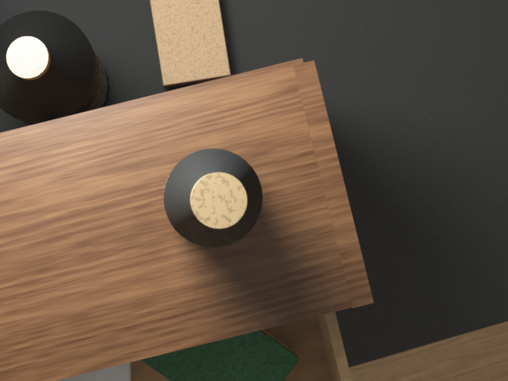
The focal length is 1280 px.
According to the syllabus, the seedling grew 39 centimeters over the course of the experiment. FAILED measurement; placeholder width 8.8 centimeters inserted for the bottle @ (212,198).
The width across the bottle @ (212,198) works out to 5.8 centimeters.
